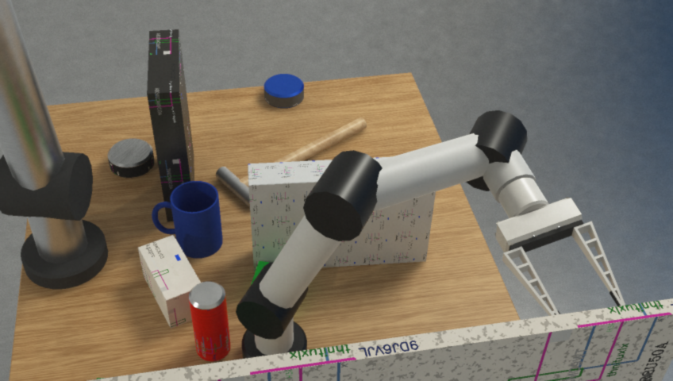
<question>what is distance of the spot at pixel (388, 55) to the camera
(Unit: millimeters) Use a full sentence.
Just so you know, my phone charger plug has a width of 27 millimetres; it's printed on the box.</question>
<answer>The depth of the spot at pixel (388, 55) is 3146 millimetres.</answer>
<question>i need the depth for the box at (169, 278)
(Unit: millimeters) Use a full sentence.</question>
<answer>The range from the camera to the box at (169, 278) is 1325 millimetres.</answer>
